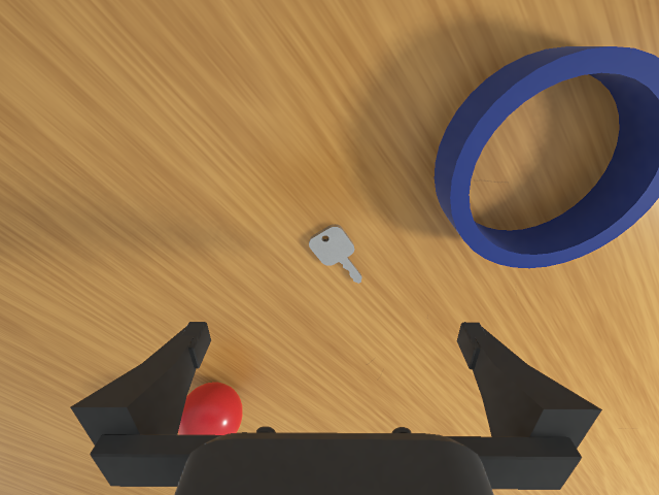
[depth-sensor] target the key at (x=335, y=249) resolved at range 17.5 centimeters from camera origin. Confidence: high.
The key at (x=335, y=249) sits 17.5 centimeters from the camera.
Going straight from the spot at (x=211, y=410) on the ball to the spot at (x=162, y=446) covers 13.3 centimeters.
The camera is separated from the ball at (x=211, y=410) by 20.7 centimeters.
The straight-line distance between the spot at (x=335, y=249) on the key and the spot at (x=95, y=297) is 14.8 centimeters.
